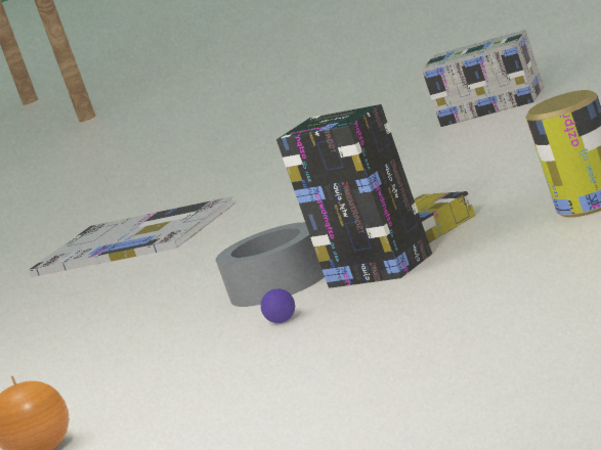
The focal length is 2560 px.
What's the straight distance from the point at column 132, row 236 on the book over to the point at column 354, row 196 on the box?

Approximately 0.61m.

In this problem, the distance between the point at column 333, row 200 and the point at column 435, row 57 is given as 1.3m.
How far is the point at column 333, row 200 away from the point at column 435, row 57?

Straight line: 1.3m.

